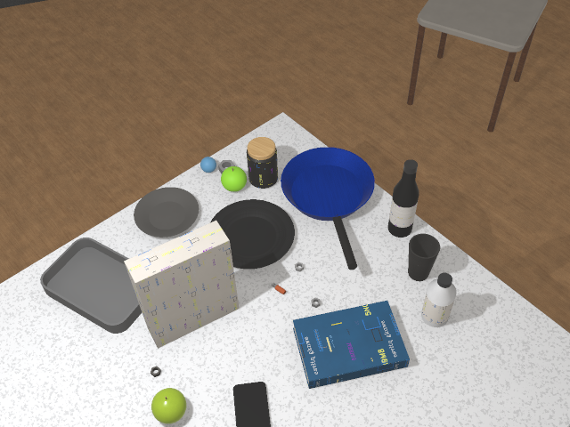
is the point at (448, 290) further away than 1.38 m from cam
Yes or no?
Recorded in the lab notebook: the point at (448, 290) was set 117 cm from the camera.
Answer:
No
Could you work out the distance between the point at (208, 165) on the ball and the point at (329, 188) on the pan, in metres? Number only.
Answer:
0.26
